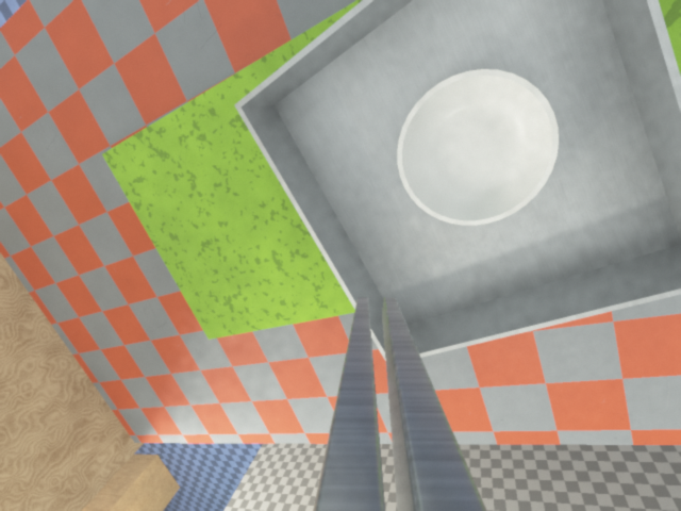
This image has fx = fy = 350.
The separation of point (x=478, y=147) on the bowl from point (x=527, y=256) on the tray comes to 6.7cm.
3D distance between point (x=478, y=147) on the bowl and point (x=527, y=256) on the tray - 6.7cm.
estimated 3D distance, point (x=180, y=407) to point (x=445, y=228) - 33.8cm.
